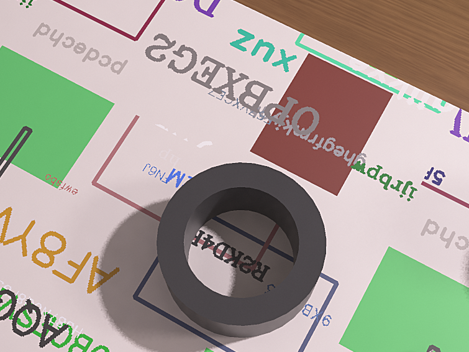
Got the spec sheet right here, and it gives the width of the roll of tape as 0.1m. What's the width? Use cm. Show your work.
Real size ≈ 10.0 cm (your figure)
Answer: 10.0 cm
